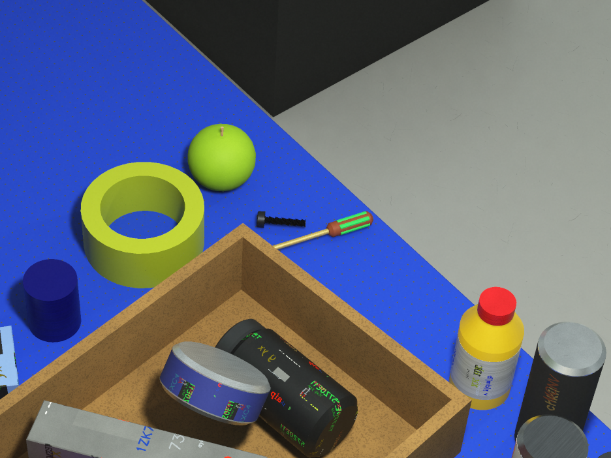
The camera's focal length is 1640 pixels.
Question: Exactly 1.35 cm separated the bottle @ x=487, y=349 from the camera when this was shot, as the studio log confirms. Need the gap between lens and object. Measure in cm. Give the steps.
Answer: 1.35 cm can't be right, so I'll go by the picture.
Physical span ≈ 5.2 cm
Edge pixels: (456, 341), (518, 355)
Span in the image = √((518 − 456)² + (355 − 341)²) = 64 px
Distance = focal length × physical span ÷ span in the image = 1640 × 5.2 ÷ 64 = 133.2 cm
